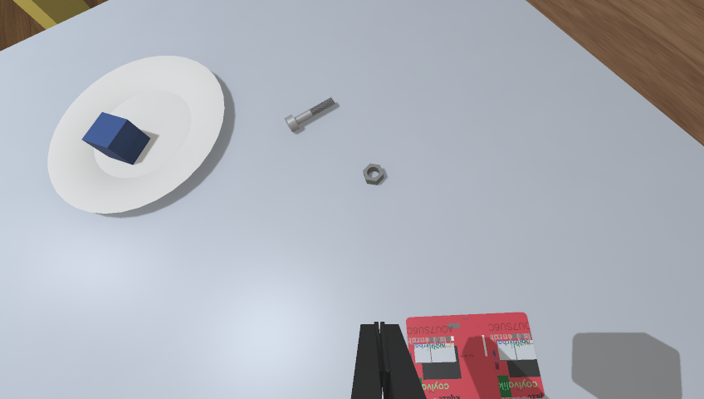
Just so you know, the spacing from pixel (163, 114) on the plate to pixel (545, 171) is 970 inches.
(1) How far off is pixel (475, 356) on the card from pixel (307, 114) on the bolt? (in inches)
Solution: 9.7 inches
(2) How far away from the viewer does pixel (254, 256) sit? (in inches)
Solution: 11.4 inches
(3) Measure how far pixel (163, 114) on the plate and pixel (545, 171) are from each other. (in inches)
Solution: I think there's been a mix-up: it looks like 14.8 inches, not 970 inches.
